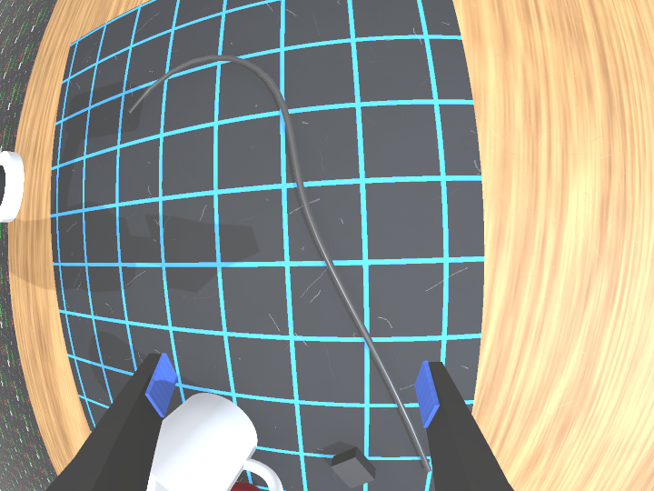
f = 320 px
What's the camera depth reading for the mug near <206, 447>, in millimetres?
167
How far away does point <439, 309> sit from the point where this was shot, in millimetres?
191
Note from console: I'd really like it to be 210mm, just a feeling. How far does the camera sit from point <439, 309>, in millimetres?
191
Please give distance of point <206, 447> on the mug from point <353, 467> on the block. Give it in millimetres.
104
